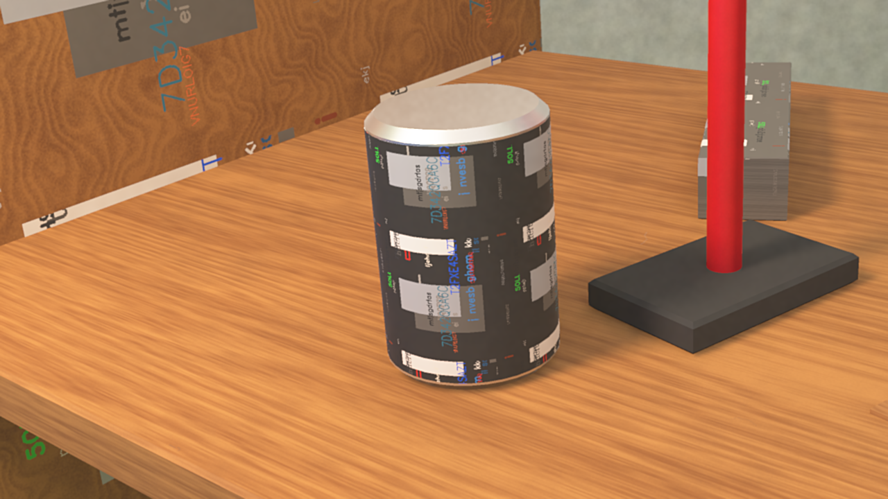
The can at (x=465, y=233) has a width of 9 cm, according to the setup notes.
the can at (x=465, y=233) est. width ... 9 cm.
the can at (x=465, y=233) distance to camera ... 58.6 cm.
